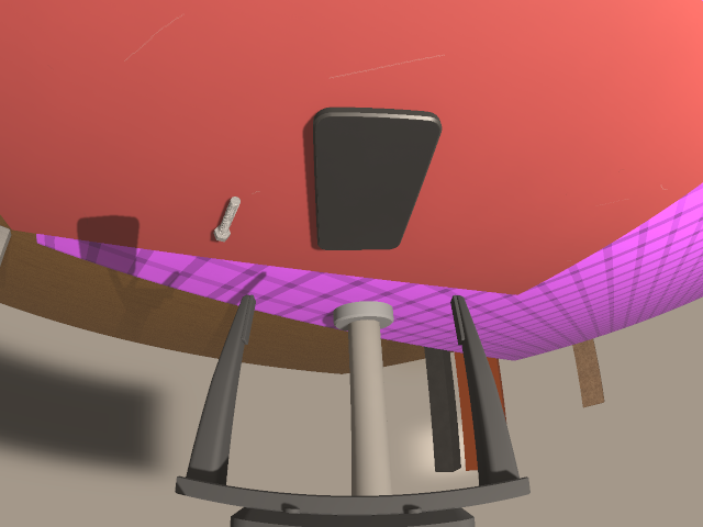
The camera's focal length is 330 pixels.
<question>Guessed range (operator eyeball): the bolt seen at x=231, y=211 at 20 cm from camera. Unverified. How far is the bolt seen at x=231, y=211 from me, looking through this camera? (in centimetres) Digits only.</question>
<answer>24</answer>
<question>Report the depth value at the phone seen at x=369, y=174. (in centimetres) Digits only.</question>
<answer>21</answer>
